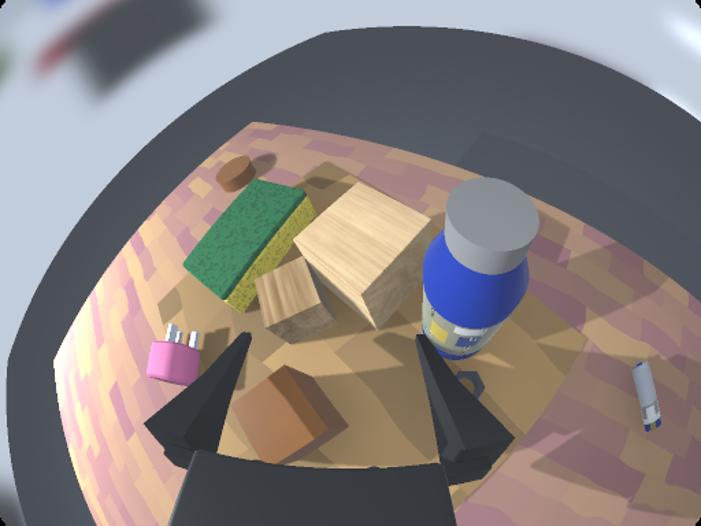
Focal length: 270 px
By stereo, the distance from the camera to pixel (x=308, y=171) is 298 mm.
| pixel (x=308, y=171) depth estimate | 298 mm |
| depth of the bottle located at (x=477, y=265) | 78 mm |
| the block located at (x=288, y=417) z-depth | 121 mm |
